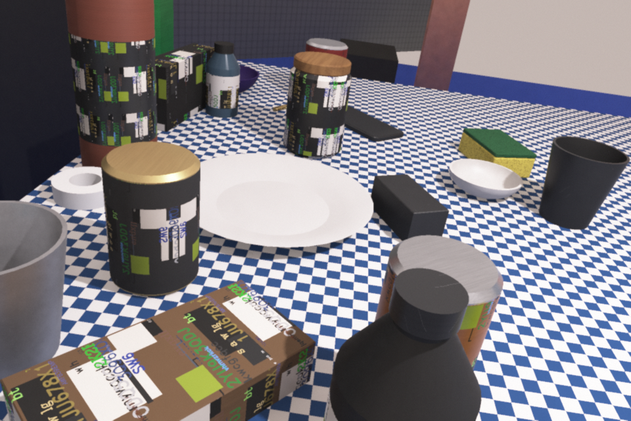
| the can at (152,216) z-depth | 38.6 cm |
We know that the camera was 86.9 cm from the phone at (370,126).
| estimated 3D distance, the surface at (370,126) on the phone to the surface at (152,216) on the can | 54.2 cm |
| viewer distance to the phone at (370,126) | 86.9 cm |
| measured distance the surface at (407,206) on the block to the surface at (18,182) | 87 cm |
